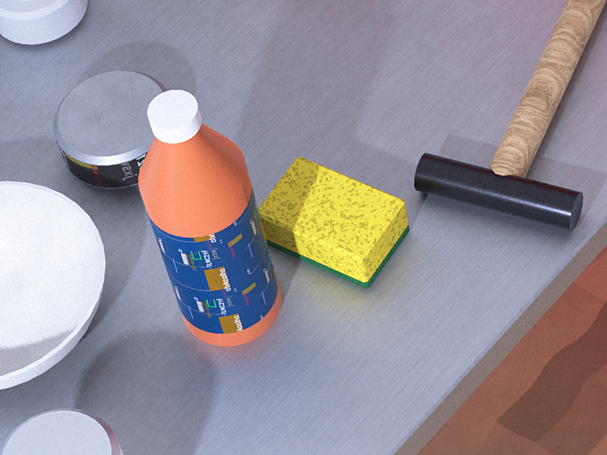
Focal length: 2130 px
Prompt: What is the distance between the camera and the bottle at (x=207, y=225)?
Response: 129 centimeters

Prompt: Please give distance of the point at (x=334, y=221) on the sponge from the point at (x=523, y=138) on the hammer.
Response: 14 centimeters

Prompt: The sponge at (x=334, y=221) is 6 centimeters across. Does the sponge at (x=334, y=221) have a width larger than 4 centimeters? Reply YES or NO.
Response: YES

